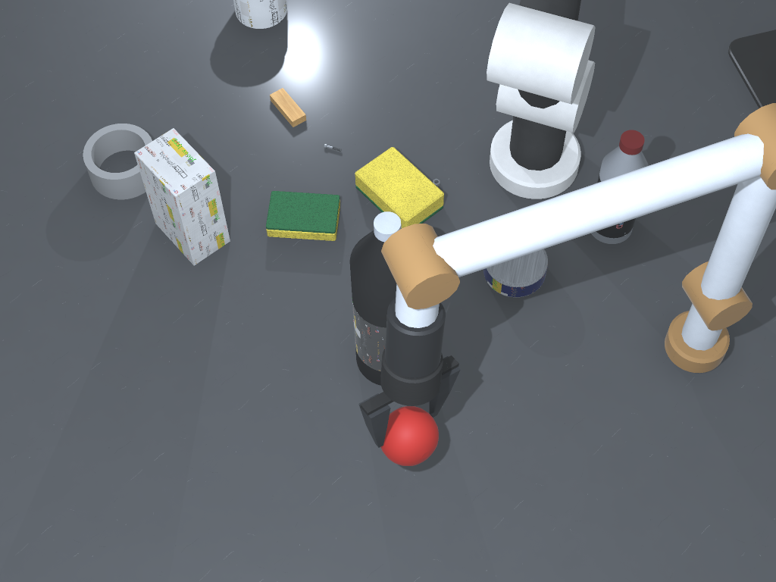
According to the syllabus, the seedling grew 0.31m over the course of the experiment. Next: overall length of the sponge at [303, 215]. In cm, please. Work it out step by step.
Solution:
Distance ≈ 170.1 cm
Edges: (267, 213), (338, 218)
Span in pixels = √((338 − 267)² + (218 − 213)²) = 71 px
Focal length ≈ 1230 px
Physical span = distance × span in pixels ÷ focal length = 170.1 × 71 ÷ 1230 = 9.8 cm
